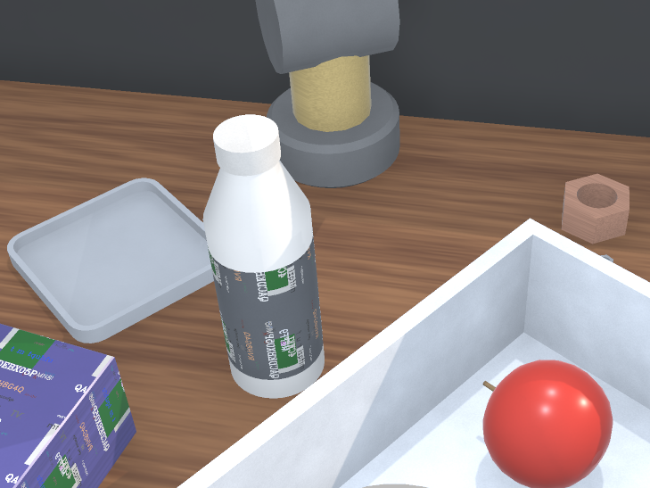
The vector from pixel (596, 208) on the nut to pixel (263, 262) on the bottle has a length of 0.237 m.
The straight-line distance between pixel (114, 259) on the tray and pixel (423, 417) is 0.228 m.
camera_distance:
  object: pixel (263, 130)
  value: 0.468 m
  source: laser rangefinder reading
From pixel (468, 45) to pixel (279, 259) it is 0.267 m.
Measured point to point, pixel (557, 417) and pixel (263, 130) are 0.18 m apart.
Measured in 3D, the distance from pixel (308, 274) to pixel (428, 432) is 0.1 m.
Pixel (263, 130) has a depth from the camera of 0.468 m.
